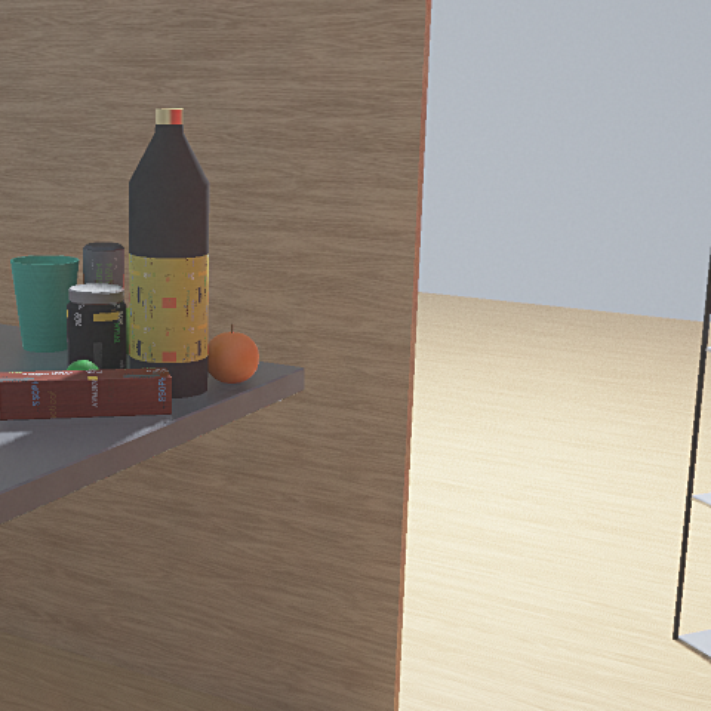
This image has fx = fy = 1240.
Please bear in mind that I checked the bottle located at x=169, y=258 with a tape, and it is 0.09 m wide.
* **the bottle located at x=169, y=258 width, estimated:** 0.09 m
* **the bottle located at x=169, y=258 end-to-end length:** 0.3 m
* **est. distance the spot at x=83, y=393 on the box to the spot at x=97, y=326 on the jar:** 0.16 m
